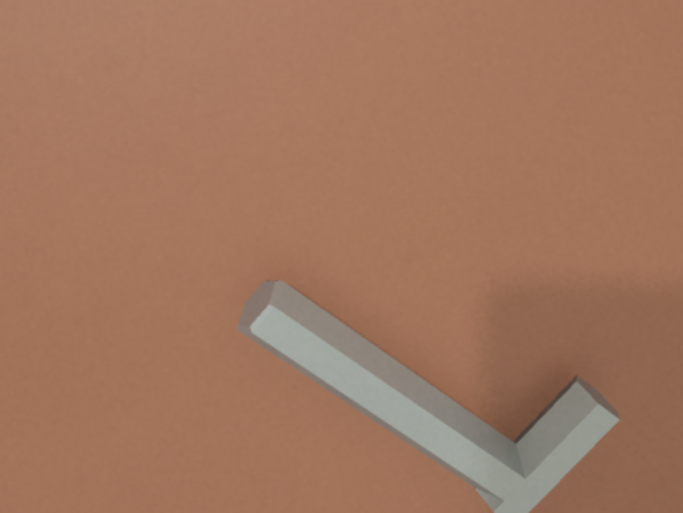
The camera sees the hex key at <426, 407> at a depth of 5.7 inches.
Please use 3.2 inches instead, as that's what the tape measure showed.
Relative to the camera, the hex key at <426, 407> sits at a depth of 3.2 inches.
